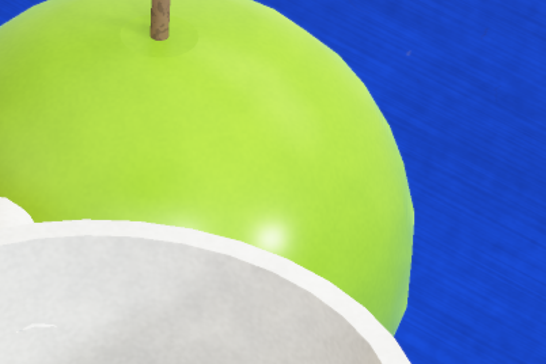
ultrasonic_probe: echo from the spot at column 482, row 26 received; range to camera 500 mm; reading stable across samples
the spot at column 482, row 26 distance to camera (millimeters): 500
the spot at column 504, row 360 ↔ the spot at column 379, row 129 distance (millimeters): 51
